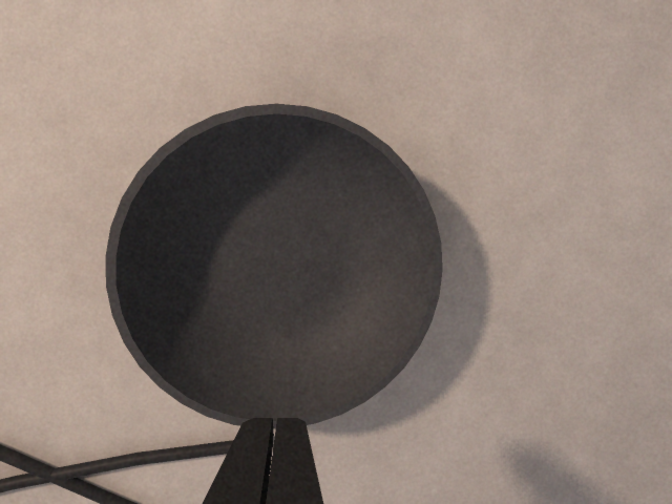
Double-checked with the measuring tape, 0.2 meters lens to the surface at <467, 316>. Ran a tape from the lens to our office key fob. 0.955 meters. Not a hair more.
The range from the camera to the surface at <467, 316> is 0.2 meters.
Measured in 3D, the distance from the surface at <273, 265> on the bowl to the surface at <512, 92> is 0.113 meters.
